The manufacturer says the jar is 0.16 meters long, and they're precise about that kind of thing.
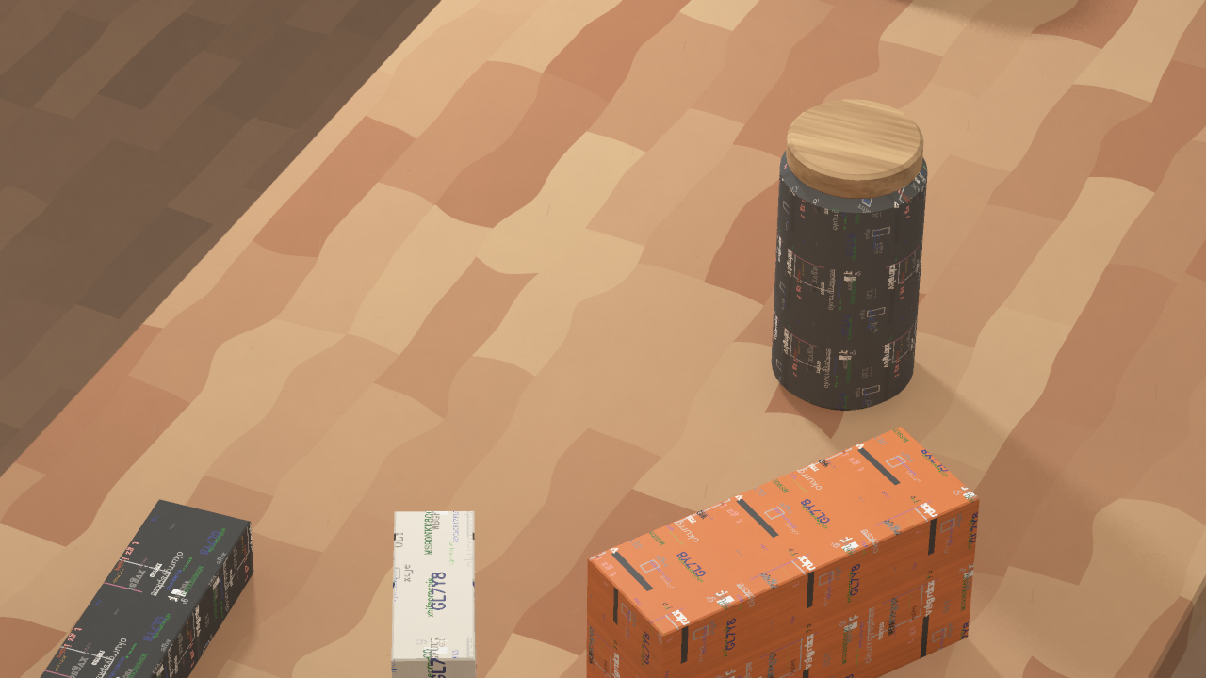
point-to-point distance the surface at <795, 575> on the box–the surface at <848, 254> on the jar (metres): 0.22
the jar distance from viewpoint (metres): 2.08
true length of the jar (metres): 0.16
